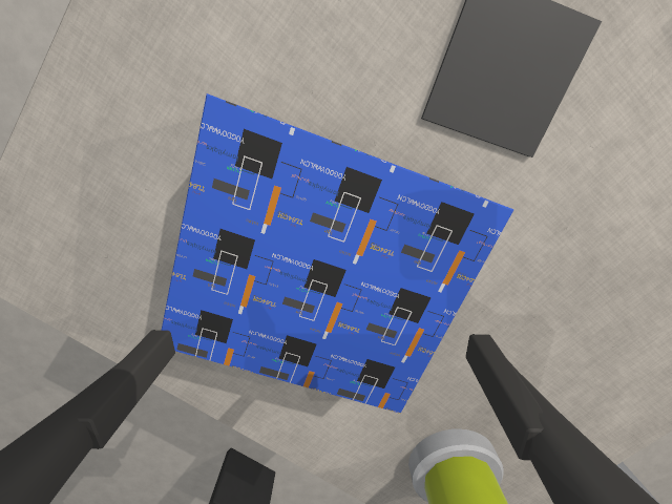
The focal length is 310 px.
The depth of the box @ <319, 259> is 17.5 centimeters.
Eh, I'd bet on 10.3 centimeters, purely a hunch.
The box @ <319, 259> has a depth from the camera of 17.5 centimeters.
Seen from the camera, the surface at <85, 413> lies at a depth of 8 centimeters.
